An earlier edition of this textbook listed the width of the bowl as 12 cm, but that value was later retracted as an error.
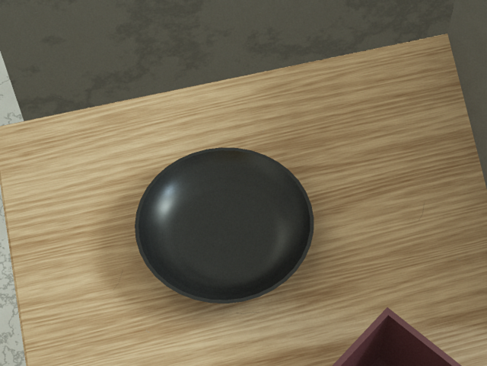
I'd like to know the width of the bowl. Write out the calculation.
Distance ≈ 84.7 cm
Endpoints: (135, 225), (313, 225)
Size in the image = 313 - 135 = 178 px
Focal length ≈ 1060 px
True size = distance * size in the image / focal length = 84.7 * 178 / 1060 = 14.2 cm
